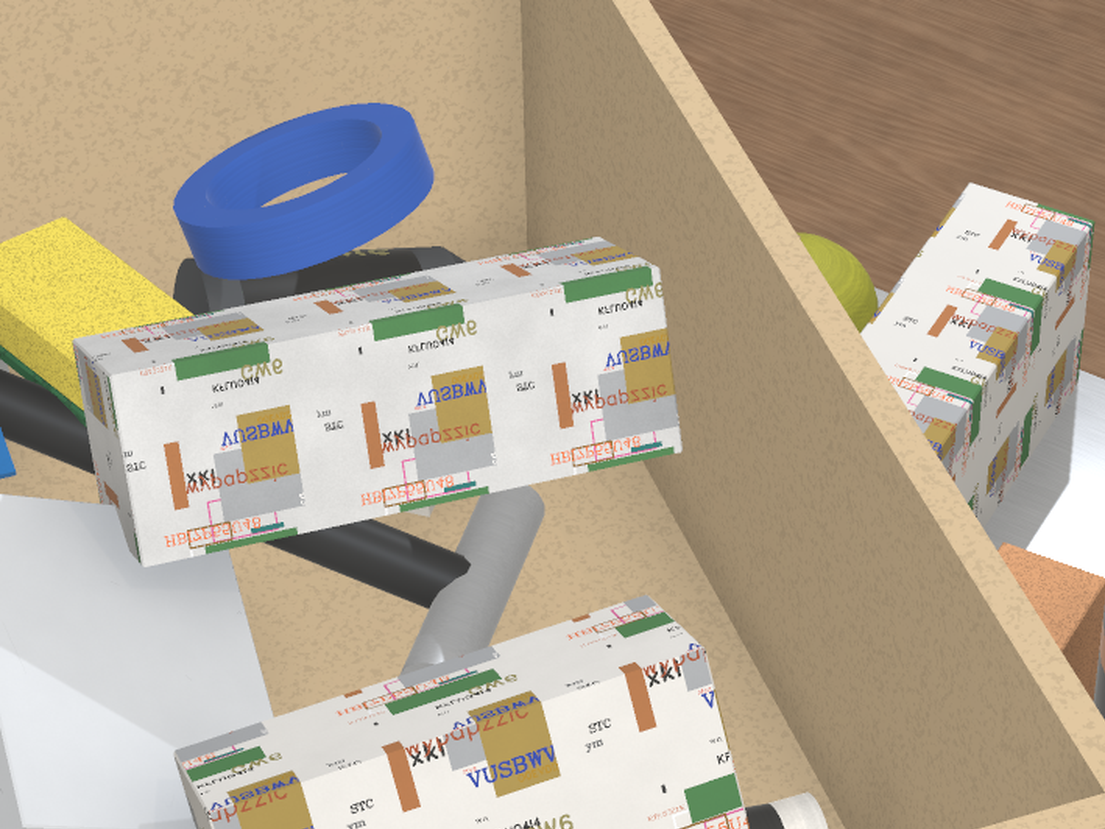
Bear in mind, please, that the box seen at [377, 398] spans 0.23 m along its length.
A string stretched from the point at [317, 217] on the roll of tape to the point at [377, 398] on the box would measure 0.19 m.
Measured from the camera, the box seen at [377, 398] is 1.49 m away.
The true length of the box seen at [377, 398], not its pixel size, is 0.23 m.
